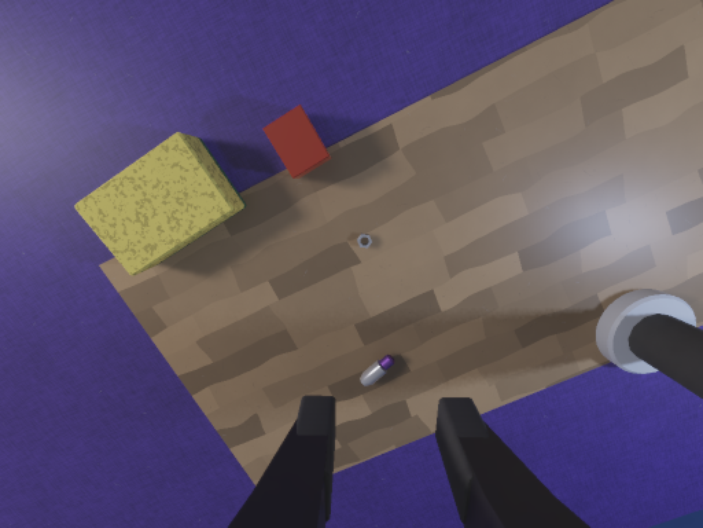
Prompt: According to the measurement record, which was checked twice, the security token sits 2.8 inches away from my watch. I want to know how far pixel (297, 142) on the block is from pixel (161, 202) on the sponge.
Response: Measured point to point, pixel (297, 142) on the block and pixel (161, 202) on the sponge are 4.9 inches apart.

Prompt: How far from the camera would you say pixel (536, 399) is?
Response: Pixel (536, 399) has a depth from the camera of 14.9 inches.

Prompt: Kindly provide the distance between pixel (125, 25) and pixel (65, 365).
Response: The 3D distance between pixel (125, 25) and pixel (65, 365) comes to 13.6 inches.

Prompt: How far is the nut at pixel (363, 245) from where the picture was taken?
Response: The camera sees the nut at pixel (363, 245) at a depth of 12.6 inches.

